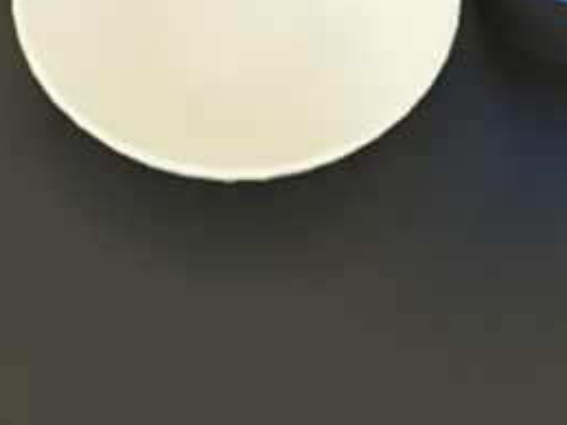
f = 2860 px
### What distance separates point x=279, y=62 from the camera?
104.4 cm

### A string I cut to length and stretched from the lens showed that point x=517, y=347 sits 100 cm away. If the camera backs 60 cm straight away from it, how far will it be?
160 cm

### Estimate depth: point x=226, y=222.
102.4 cm

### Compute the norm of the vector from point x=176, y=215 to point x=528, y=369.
13.8 cm

